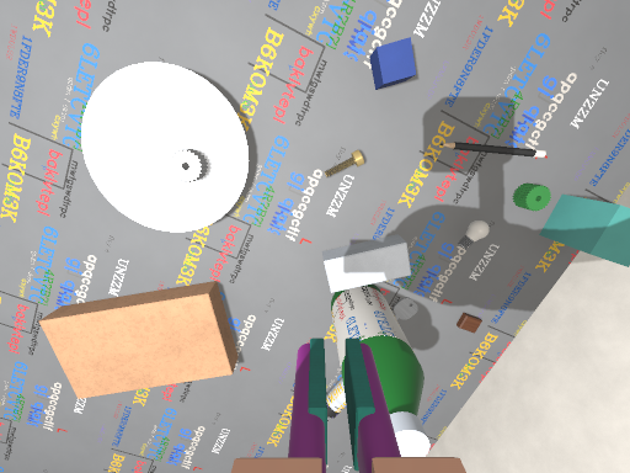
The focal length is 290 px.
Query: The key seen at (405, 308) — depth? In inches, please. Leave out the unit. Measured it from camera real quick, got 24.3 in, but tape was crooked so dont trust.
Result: 13.8
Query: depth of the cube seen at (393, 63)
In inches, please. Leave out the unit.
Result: 9.9
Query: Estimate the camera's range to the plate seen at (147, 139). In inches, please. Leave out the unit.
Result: 11.2
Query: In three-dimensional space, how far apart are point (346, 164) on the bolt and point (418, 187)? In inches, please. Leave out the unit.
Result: 3.3
